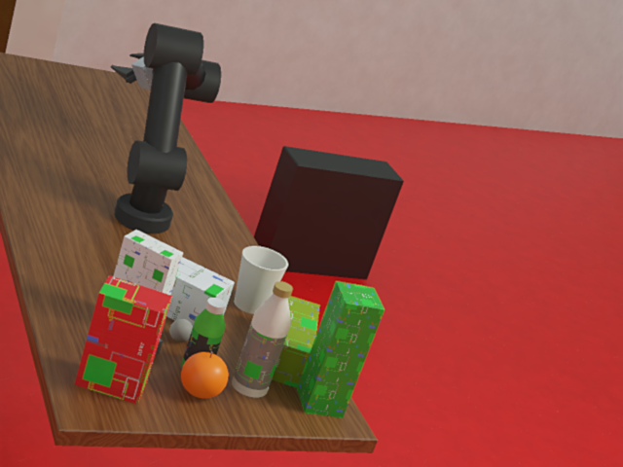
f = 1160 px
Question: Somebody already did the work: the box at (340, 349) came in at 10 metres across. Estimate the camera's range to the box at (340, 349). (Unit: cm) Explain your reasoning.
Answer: 10 metres can't be right, so I'll go by the picture.
True size: about 8.9 cm
Endpoints: (314, 341), (365, 359)
Apparent size = sqrt((365 - 314)^2 + (359 - 341)^2) = 54 px
Distance = focal length * true size / apparent size = 1160 * 8.9 / 54 = 191.2 cm
